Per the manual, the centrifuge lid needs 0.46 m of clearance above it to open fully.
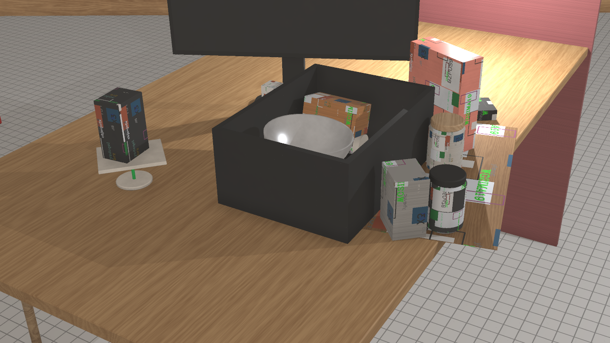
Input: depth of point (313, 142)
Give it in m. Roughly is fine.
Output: The depth is 1.6 m.
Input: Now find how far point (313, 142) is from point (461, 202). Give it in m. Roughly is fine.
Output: About 0.3 m.
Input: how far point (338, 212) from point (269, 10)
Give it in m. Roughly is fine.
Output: Around 0.6 m, point to point.
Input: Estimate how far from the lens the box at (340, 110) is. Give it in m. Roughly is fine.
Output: Somewhere near 1.6 m.
